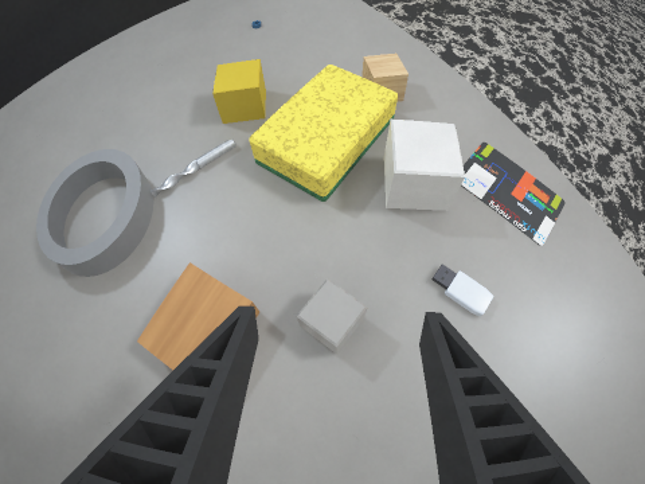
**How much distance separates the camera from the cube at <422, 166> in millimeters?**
roughly 221 mm

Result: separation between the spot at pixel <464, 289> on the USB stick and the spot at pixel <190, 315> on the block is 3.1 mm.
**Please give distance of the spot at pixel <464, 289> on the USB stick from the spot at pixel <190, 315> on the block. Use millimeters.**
Roughly 169 mm. The 3.1 mm figure must have the wrong number or unit.

